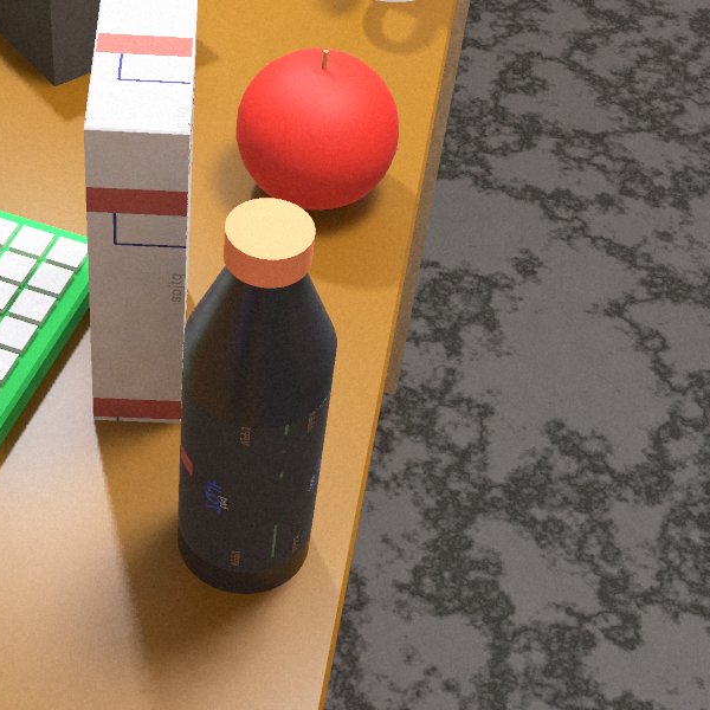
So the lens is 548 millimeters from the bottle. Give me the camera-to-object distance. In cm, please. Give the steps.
Depth ~ 54.8 cm (your figure)
Answer: 54.8 cm
